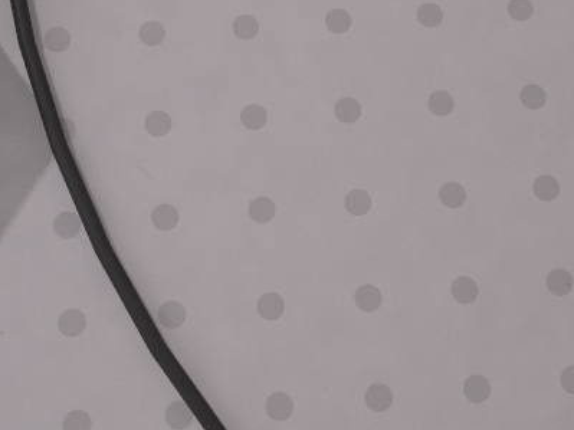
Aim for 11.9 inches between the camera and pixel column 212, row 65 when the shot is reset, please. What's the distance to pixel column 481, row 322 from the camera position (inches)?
8.5 inches
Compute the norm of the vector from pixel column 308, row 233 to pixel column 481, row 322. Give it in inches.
2.3 inches
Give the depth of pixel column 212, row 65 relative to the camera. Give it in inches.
8.9 inches
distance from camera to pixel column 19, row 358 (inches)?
8 inches
